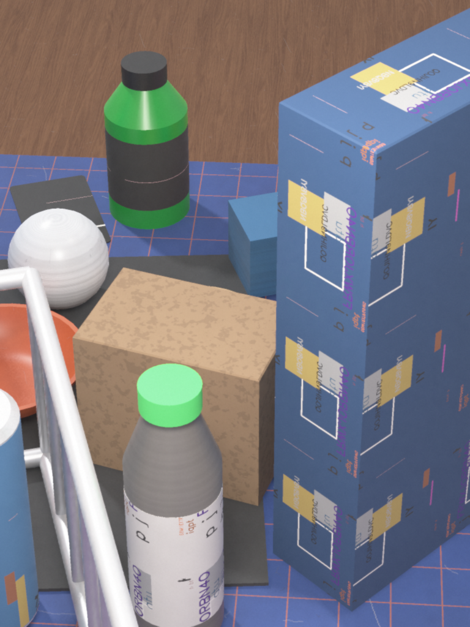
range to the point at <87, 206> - 118.9cm
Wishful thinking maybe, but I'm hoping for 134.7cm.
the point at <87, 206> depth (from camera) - 118.9cm
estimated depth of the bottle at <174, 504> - 80.8cm
